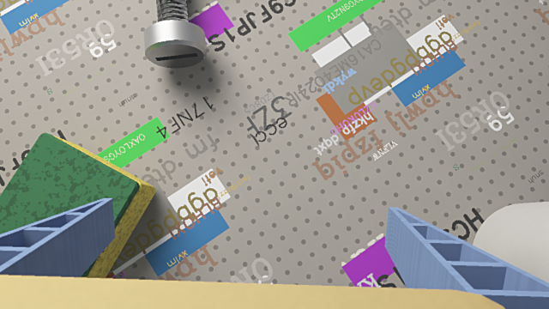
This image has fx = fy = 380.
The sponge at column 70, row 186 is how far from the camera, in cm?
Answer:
20.5
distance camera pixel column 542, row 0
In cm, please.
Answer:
26.8
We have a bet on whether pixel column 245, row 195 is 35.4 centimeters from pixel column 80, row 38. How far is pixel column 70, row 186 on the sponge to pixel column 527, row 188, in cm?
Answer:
27.9
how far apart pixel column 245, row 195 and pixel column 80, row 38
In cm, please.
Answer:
15.8
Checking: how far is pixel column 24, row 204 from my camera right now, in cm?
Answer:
20.3
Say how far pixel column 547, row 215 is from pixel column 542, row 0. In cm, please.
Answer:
16.9
